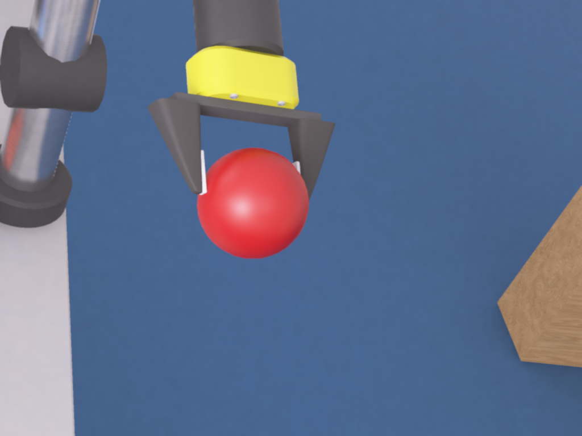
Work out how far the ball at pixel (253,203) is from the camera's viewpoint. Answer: ~607 millimetres
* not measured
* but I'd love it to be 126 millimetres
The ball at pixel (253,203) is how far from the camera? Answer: ~607 millimetres
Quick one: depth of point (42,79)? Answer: ~965 millimetres
